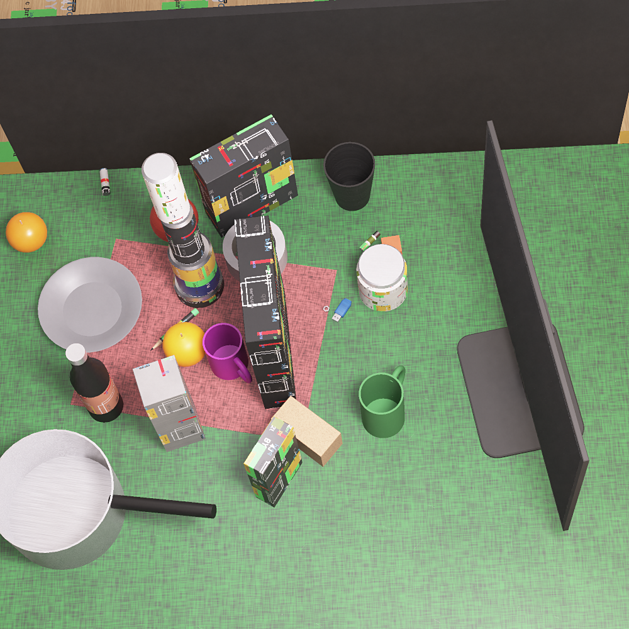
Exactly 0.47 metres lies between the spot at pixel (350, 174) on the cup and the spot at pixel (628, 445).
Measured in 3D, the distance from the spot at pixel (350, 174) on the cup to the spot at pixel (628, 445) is 0.47 metres.
